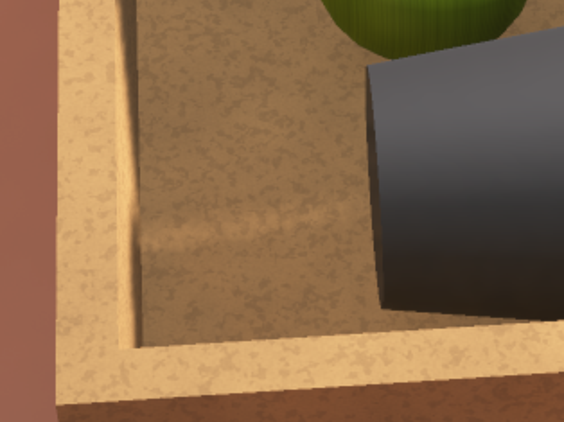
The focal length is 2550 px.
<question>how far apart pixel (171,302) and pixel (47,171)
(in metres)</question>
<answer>Around 0.054 meters.</answer>
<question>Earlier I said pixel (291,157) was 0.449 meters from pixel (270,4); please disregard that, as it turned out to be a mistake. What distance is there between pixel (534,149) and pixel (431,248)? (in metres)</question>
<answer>Somewhere around 0.03 meters.</answer>
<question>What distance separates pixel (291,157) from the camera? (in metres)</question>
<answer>I'd estimate 0.622 meters.</answer>
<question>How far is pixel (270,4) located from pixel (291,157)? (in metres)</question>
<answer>It comes to 0.052 meters.</answer>
